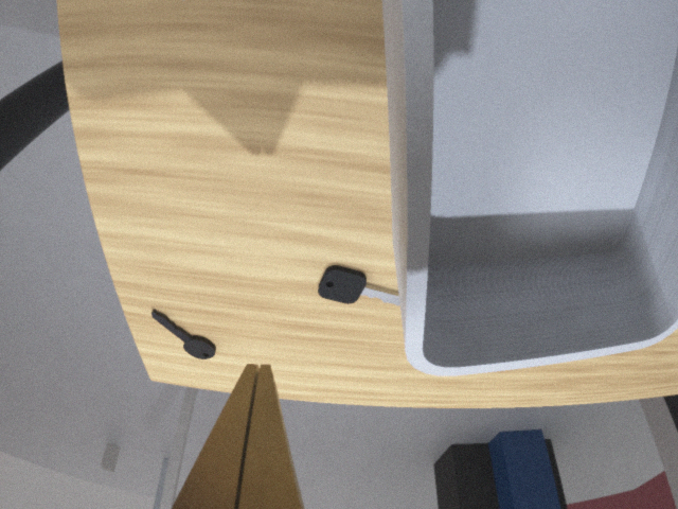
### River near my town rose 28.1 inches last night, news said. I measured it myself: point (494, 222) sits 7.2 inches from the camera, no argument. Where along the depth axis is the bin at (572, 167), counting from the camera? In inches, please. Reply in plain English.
The distance between the lens and the bin at (572, 167) is 6.4 inches.

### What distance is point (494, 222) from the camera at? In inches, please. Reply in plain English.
The distance between the lens and point (494, 222) is 7.2 inches.

